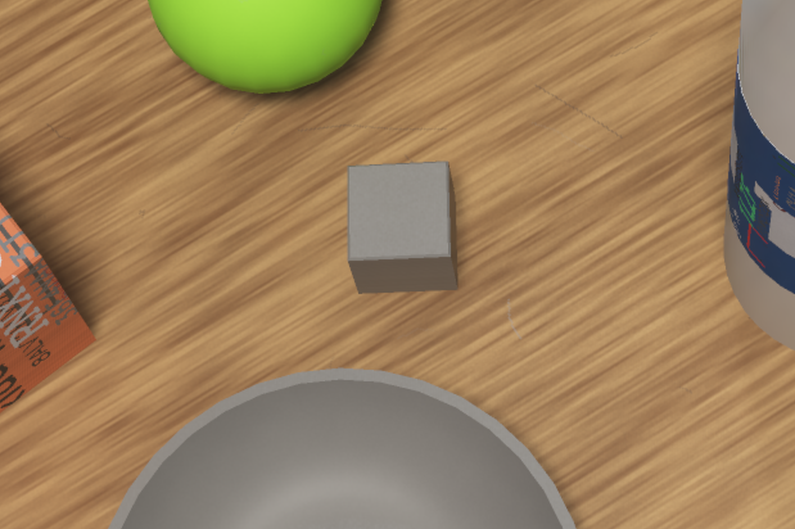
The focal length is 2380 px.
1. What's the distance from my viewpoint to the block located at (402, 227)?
606 mm
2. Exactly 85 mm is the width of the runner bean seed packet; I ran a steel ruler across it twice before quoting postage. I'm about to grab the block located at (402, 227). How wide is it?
27 mm
